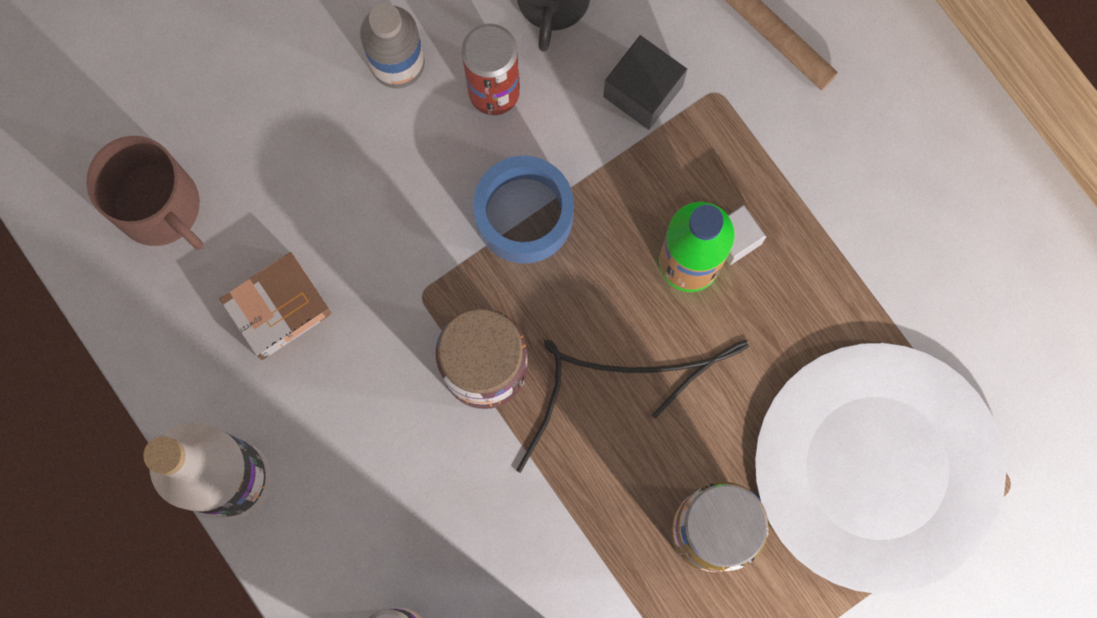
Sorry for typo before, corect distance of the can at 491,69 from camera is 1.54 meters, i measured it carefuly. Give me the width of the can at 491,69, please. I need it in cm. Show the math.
Distance from the camera ≈ 154.0 cm, as given
Endpoints: (465, 71), (518, 67)
Size in the image = √((518 − 465)² + (71 − 67)²) = 53 px
Focal length ≈ 1630 px
Physical size = distance from the camera × size in the image / focal length = 154.0 × 53 / 1630 = 5.0 cm
